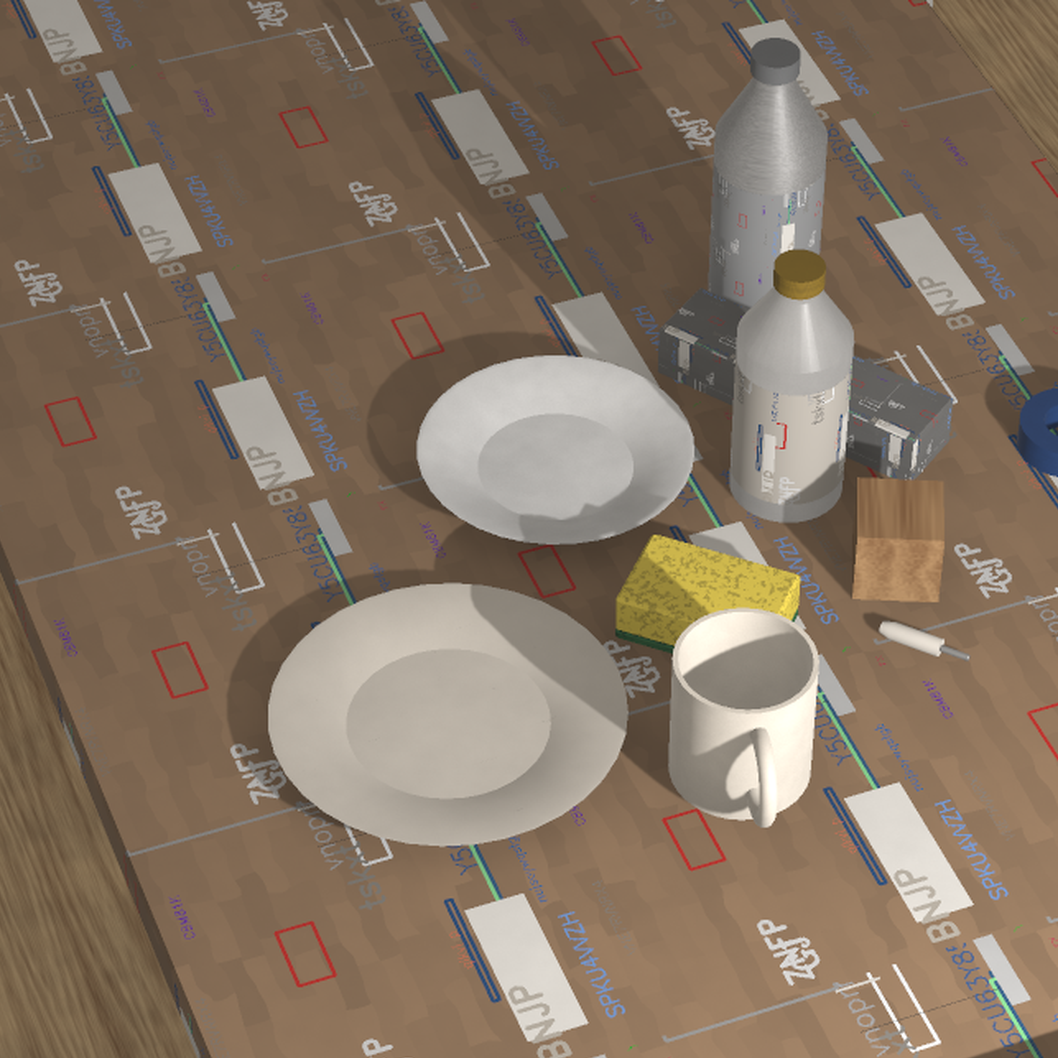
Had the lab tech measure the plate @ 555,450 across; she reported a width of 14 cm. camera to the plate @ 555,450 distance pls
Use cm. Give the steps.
Actual size = 14.0 cm (given)
Edge pixels: (418, 450), (693, 450)
Apparent size = 693 − 418 = 275 px
Focal length ≈ 3780 px
Distance from the camera = focal length × actual size / apparent size = 3780 × 14.0 / 275 = 192.4 cm
